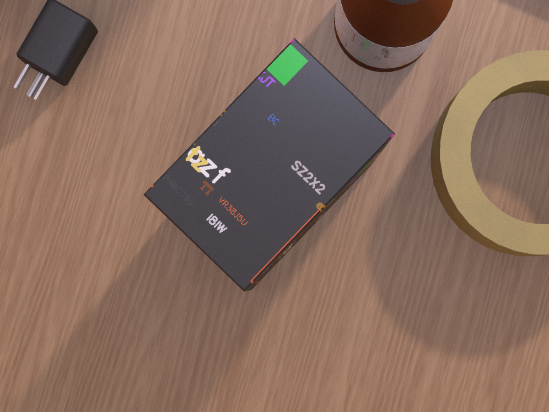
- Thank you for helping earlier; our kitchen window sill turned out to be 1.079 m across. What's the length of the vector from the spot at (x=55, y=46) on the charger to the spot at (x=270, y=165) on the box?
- 0.188 m
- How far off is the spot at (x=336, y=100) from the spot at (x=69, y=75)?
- 0.208 m
